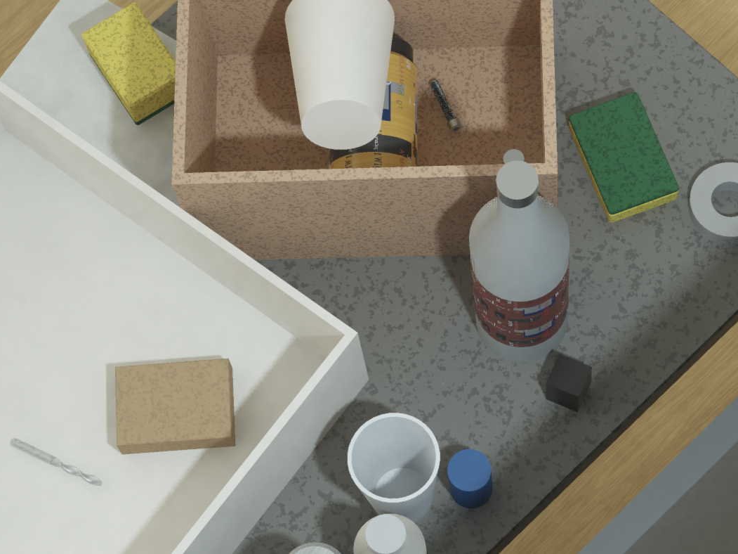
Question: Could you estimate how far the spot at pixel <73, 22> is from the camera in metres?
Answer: 2.07

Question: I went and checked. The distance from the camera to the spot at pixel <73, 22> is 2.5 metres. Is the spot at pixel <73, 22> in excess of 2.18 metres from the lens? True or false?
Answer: True.

